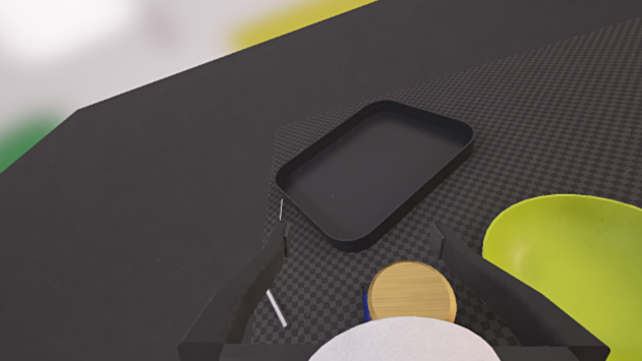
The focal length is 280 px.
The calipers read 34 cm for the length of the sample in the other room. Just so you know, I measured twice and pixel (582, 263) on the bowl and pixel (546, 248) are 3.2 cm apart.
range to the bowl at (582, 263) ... 29.6 cm
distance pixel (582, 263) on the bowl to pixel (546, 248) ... 3.2 cm
